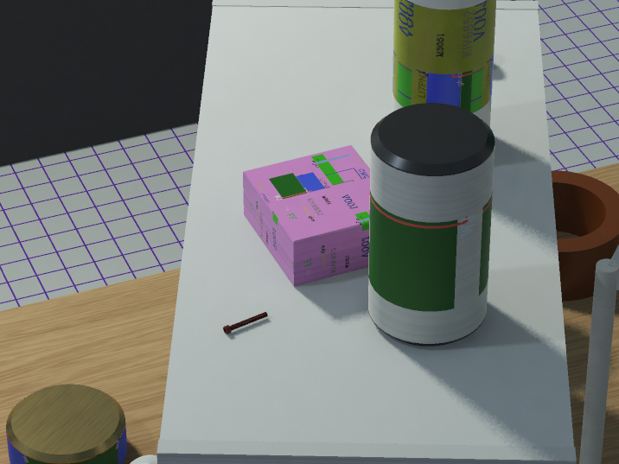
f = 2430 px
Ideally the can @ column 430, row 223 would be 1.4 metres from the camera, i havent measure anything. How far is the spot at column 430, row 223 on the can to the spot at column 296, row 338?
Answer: Roughly 0.11 metres in a straight line.
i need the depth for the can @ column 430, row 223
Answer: It's about 1.28 metres away.
